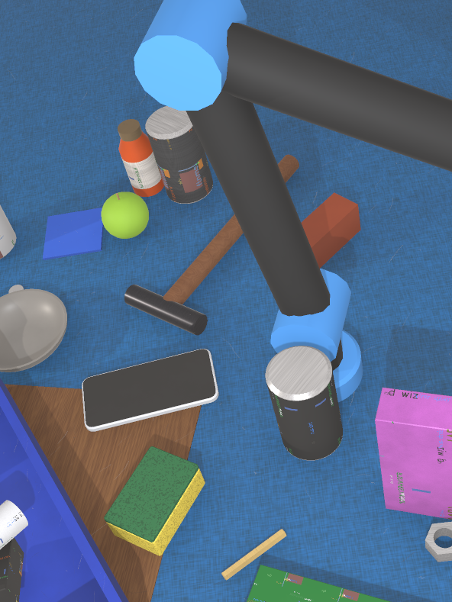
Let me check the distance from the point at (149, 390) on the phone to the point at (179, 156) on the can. 322 mm
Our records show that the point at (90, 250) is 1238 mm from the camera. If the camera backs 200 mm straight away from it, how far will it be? 1438 mm
